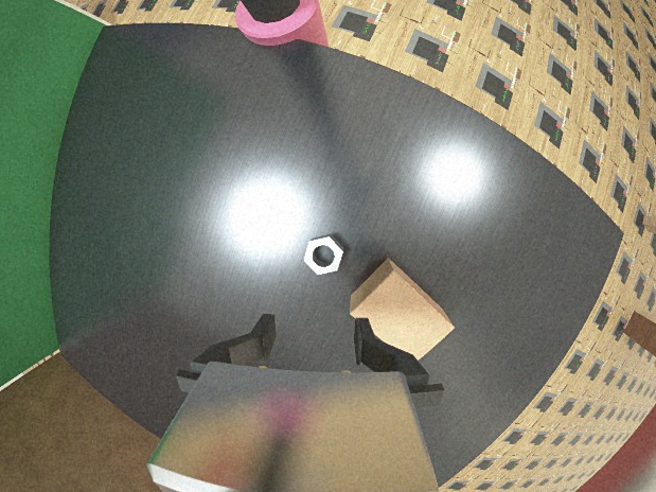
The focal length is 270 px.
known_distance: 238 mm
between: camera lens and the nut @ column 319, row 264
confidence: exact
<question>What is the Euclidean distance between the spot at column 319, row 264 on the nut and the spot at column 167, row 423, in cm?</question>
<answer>40.5 cm</answer>
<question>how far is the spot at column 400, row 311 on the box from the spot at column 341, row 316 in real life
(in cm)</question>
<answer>I get 6.9 cm.</answer>
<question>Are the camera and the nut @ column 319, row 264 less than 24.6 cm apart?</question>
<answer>Yes.</answer>
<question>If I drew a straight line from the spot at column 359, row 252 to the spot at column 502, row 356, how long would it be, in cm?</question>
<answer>Straight line: 21.2 cm.</answer>
